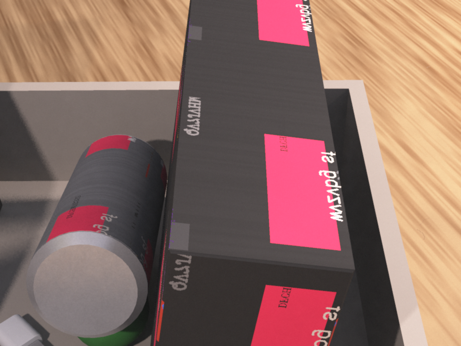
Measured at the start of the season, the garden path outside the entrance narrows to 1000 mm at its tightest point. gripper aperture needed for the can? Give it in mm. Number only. 53
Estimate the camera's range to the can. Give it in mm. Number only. 338
